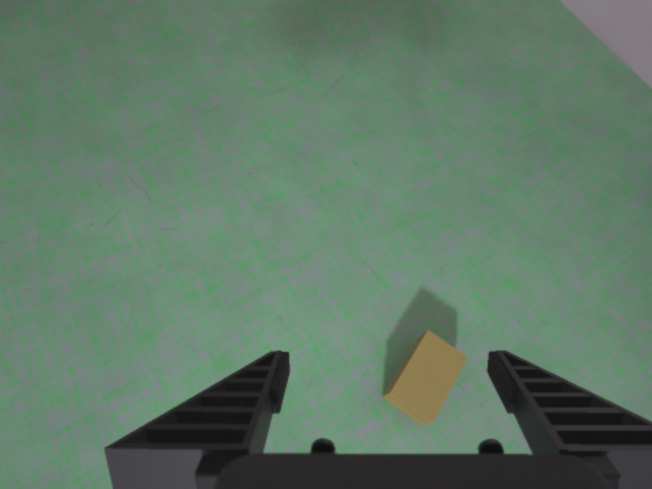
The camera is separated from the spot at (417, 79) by 414 mm.
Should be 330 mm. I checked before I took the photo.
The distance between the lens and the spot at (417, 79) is 330 mm.
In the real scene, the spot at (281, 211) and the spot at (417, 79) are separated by 155 mm, point to point.
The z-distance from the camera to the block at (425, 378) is 216 mm.
